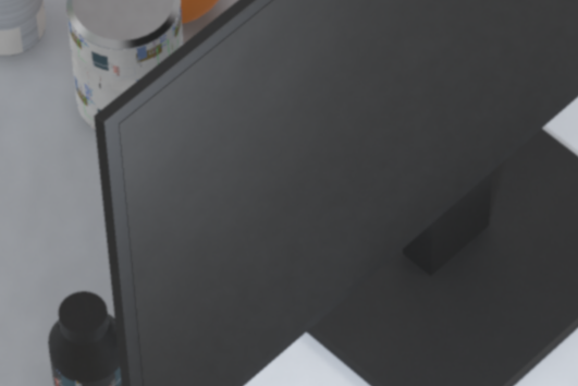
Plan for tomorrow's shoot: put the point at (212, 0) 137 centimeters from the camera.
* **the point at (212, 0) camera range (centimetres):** 223
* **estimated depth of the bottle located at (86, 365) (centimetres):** 201
